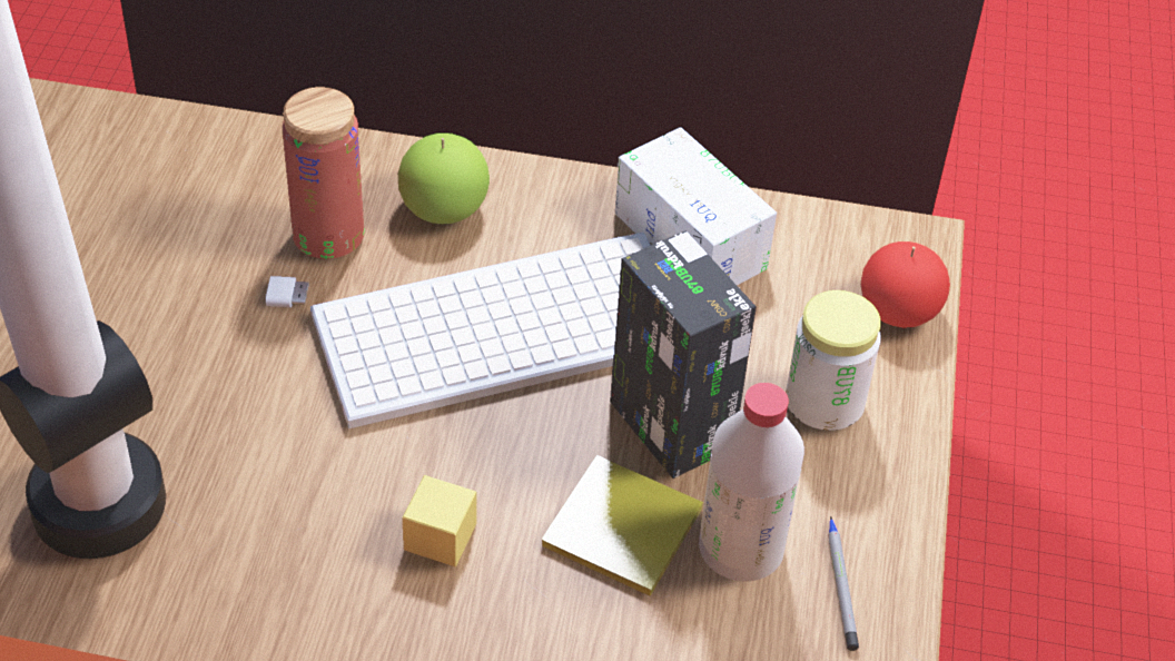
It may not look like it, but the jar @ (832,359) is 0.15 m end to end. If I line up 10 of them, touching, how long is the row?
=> 1.5 m
